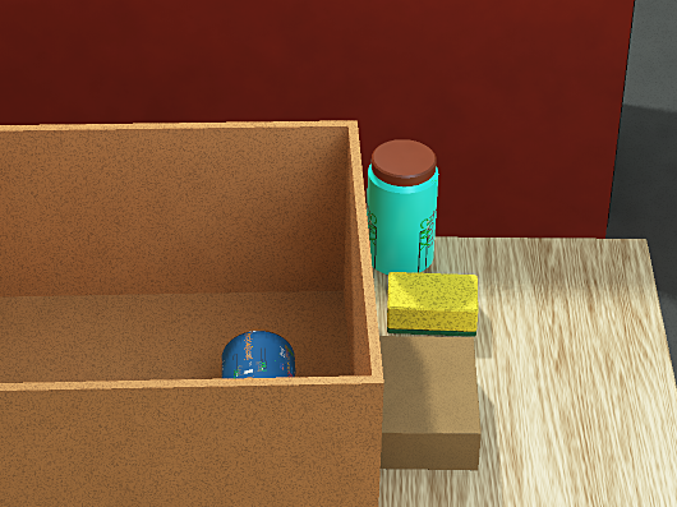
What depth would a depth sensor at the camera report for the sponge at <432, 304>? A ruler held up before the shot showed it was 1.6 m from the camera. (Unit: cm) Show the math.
Distance = 160.0 cm, as given
There's nothing to calculate: the depth is 160.0 cm.
